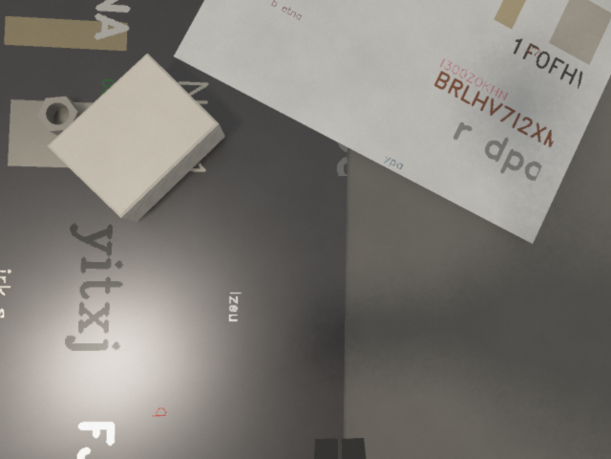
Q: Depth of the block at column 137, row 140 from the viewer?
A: 0.231 meters
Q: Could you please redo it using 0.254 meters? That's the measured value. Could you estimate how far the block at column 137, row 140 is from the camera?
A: 0.254 meters
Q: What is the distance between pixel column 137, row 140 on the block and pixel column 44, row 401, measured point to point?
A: 0.147 meters
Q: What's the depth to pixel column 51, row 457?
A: 0.274 meters
